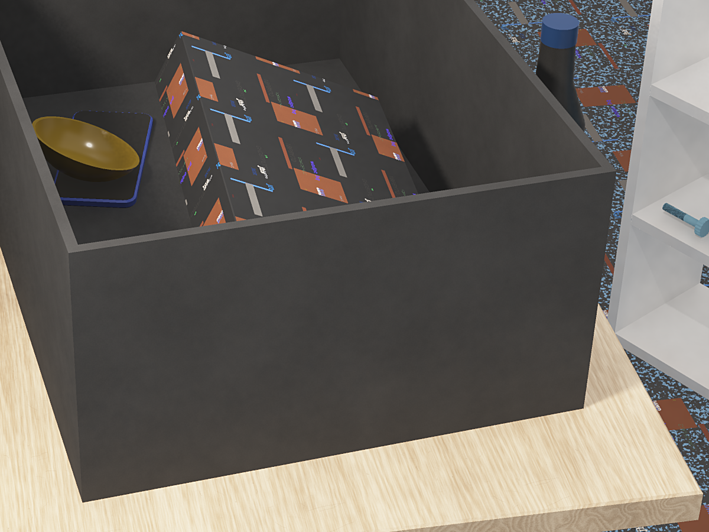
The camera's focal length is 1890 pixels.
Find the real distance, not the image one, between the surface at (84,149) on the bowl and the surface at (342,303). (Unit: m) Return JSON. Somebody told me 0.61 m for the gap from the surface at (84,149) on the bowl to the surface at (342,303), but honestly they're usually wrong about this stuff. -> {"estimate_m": 0.48}
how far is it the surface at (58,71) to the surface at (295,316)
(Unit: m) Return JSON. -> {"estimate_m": 0.6}
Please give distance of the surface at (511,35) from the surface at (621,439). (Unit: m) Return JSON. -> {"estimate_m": 2.4}
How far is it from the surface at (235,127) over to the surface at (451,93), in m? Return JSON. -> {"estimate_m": 0.24}
